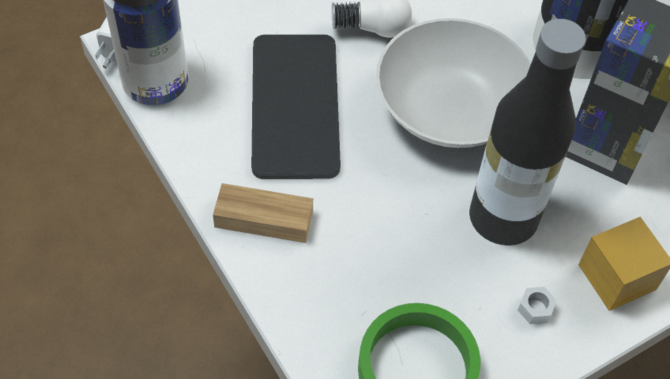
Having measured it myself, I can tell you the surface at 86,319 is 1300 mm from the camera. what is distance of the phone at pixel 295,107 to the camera 705 mm
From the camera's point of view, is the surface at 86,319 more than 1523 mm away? no
